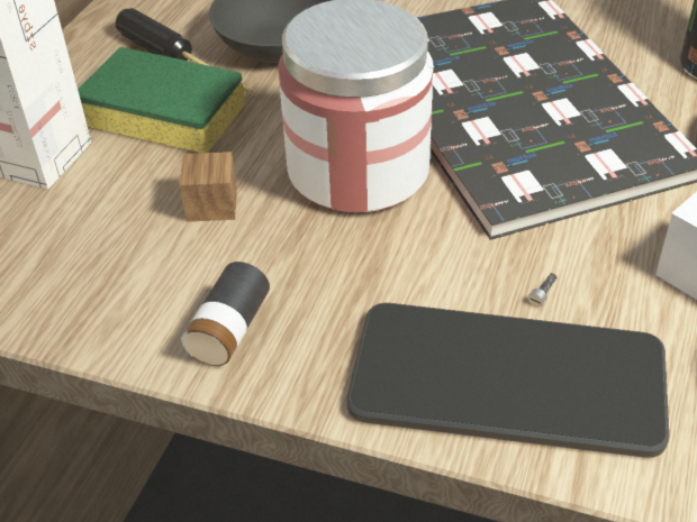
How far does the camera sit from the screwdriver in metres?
Maybe 0.678 metres.

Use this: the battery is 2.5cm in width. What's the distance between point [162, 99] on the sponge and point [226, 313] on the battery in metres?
Straight line: 0.187 metres.

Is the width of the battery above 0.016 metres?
yes

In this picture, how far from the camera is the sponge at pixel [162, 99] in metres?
The depth is 0.616 metres.

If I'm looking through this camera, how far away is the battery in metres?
That's 0.493 metres.

